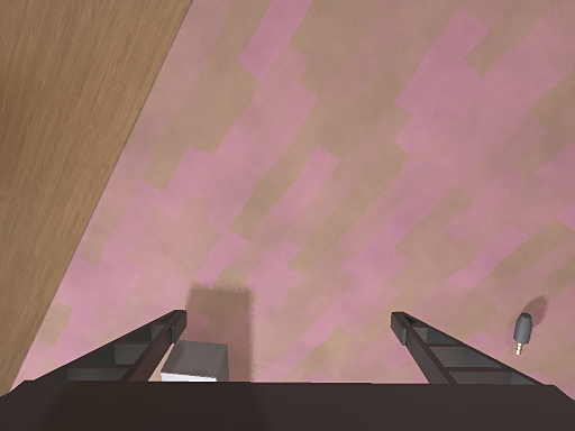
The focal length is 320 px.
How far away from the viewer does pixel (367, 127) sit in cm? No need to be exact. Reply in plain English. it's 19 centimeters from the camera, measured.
The scene depth at pixel (367, 127) is 19 centimeters.
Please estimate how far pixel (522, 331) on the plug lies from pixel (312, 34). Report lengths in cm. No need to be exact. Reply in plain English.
A straight line from pixel (522, 331) on the plug to pixel (312, 34) would be 24 centimeters long.
